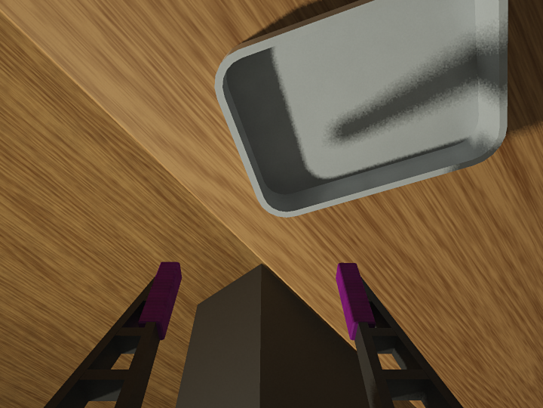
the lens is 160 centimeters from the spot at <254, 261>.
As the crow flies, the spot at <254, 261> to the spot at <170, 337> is 65.9 centimeters.
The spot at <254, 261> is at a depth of 160 centimeters.
